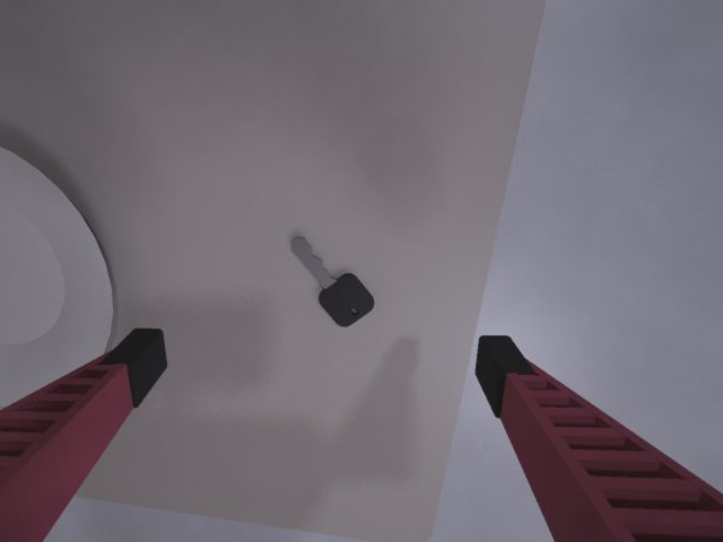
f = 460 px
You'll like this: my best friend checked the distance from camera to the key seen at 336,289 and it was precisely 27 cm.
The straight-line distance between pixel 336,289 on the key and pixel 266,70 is 12.5 cm.
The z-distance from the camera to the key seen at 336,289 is 27 cm.
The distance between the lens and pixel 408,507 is 32.5 cm.
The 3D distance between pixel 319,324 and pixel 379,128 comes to 12.1 cm.
